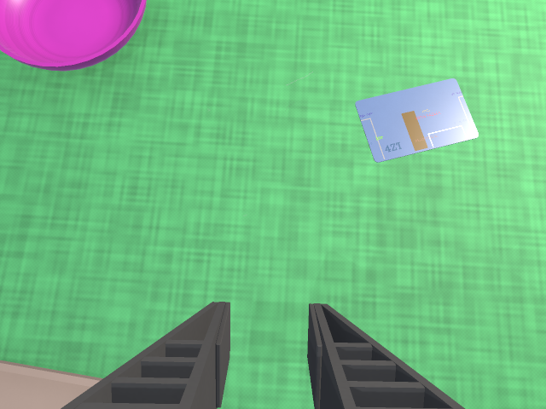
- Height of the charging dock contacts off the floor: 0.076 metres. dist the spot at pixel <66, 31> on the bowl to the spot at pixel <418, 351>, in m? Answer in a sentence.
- Measured in 3D, the distance from the spot at pixel <66, 31> on the bowl to the spot at pixel <418, 351> is 0.368 metres.
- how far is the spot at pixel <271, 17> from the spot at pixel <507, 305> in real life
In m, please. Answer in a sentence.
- The 3D distance between the spot at pixel <507, 305> and the spot at pixel <271, 17> comes to 0.291 metres.
